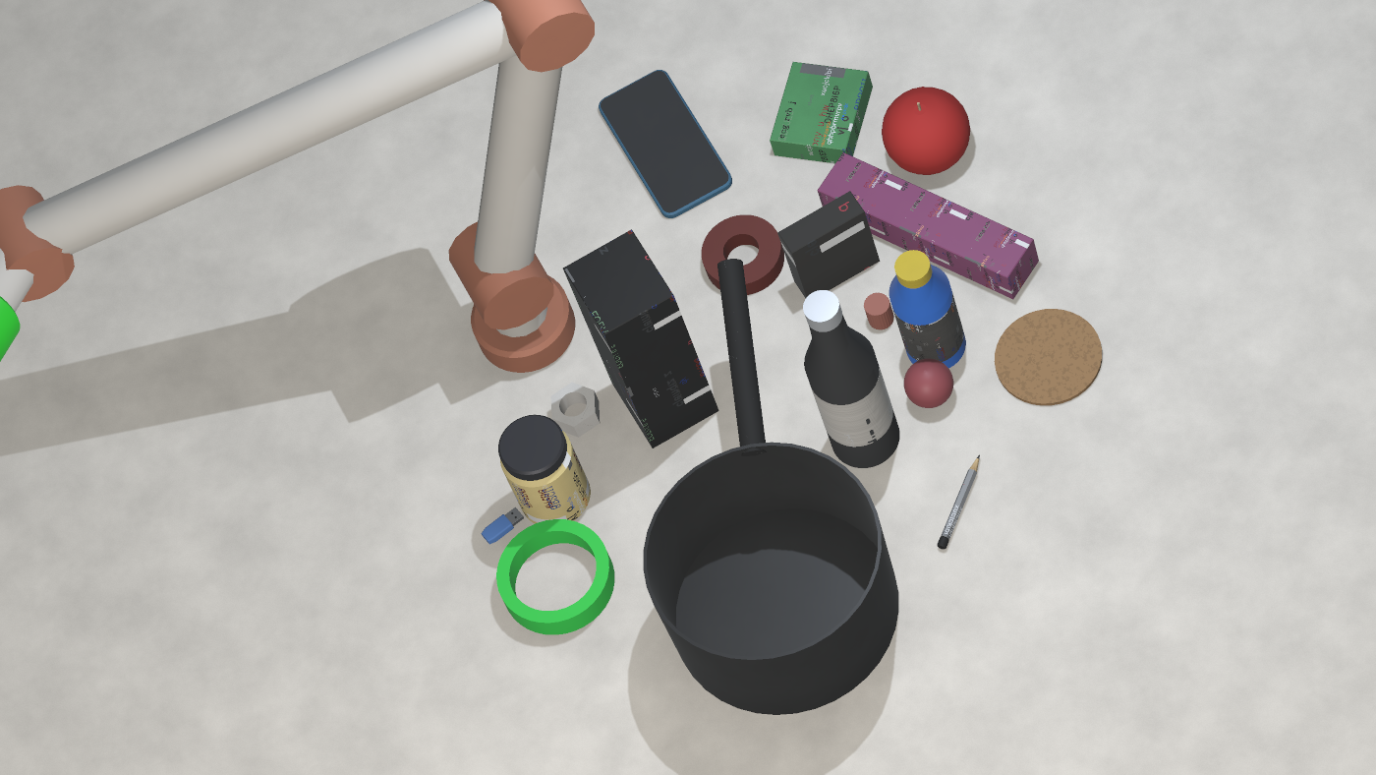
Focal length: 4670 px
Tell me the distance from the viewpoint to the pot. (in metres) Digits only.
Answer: 3.97
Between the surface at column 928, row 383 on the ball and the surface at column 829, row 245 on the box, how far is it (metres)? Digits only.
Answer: 0.15
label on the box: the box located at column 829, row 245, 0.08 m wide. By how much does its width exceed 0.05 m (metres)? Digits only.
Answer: 0.03
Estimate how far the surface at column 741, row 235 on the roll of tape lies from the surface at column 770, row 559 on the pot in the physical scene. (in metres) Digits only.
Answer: 0.32
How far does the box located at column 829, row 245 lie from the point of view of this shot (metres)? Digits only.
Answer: 4.15
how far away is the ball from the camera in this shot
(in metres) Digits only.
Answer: 4.09
